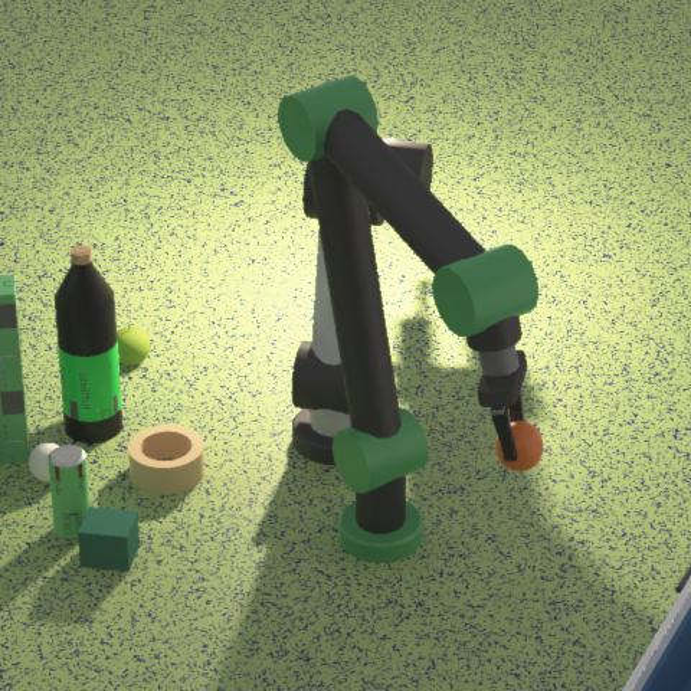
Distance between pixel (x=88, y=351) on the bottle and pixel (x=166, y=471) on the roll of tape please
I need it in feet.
about 0.7 ft
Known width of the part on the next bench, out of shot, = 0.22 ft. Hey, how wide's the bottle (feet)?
about 0.3 ft
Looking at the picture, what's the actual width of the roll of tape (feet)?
about 0.3 ft
